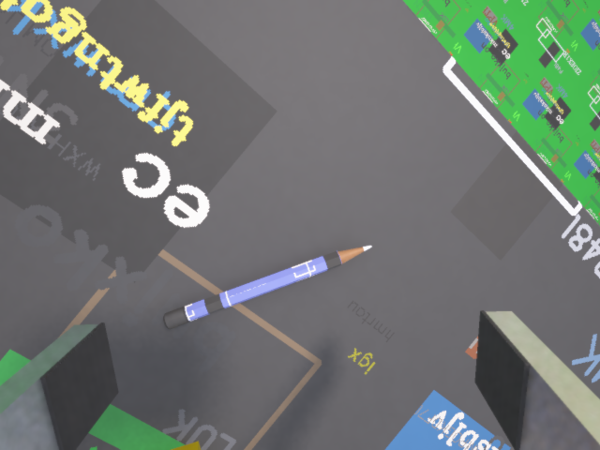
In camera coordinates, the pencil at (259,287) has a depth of 18.4 cm.
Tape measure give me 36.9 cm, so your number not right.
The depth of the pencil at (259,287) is 36.9 cm.
